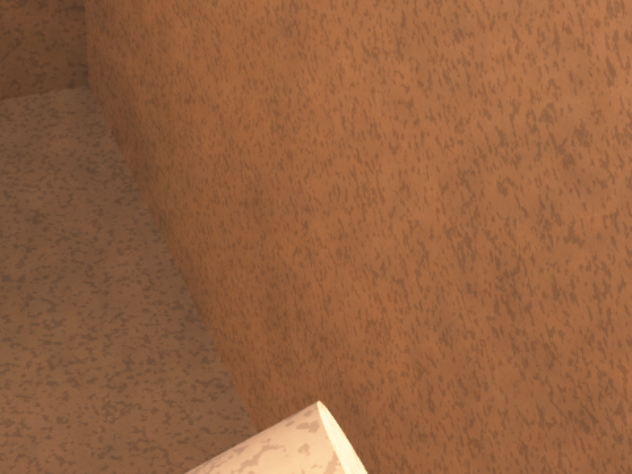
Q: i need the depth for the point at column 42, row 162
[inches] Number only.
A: 23.4
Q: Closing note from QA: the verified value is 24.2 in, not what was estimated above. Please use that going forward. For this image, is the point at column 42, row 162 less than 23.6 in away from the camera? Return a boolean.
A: false
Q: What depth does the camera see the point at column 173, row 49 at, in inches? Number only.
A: 21.2
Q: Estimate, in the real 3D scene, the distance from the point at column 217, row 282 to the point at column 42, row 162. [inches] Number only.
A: 3.7
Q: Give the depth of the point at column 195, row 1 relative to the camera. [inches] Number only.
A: 20.1
